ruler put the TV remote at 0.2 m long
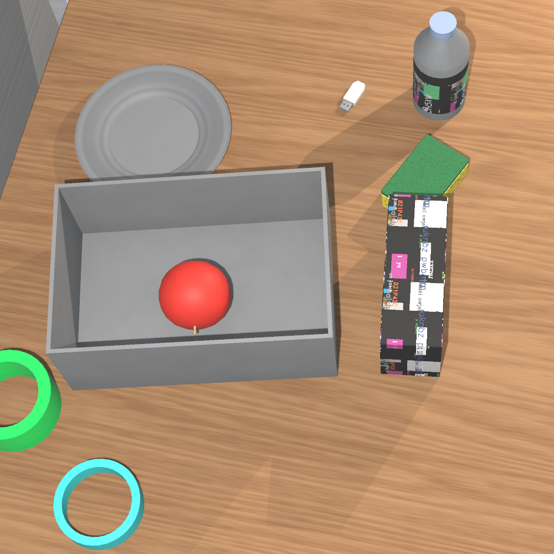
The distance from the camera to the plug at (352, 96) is 1.54 m.
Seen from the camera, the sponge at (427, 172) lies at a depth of 1.46 m.
